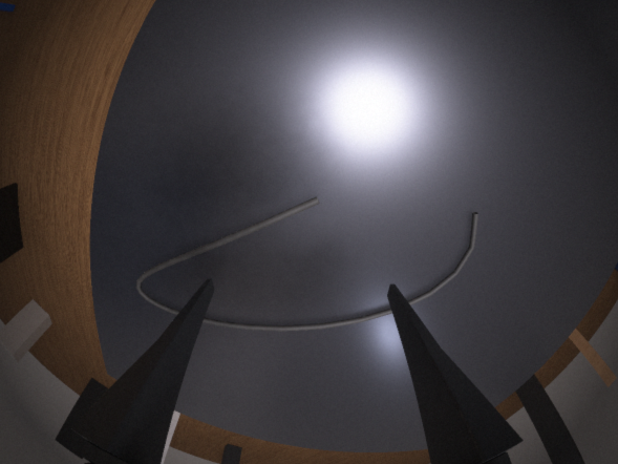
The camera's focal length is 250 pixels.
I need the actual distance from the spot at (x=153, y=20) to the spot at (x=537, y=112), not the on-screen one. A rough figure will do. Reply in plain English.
Approximately 32 centimetres.

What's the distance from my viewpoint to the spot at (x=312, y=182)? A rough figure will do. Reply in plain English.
Around 16 centimetres.

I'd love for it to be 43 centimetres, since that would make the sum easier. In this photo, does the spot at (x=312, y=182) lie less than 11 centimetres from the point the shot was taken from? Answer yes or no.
no

